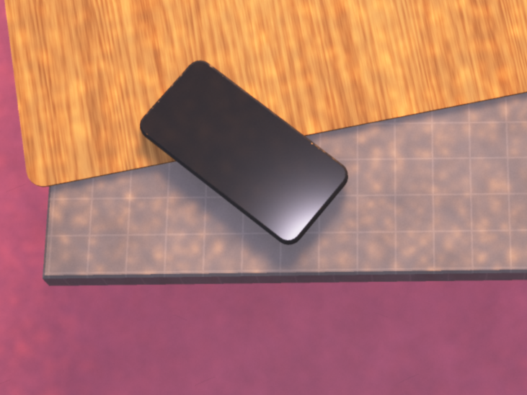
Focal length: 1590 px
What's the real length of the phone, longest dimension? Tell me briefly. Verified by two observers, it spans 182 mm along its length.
From what you told me, 182 mm.
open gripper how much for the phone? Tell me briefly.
87 mm
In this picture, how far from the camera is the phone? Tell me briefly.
1418 mm.
